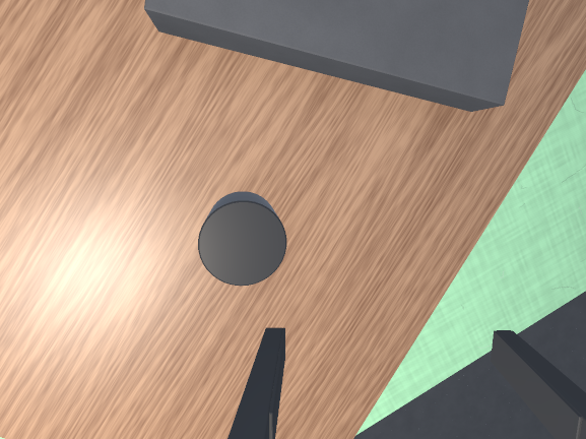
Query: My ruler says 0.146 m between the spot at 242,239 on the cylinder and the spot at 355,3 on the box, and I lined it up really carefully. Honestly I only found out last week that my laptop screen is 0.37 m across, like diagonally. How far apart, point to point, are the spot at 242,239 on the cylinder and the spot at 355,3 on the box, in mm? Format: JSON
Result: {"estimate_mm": 146}
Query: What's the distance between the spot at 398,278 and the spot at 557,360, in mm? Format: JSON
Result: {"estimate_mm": 1671}
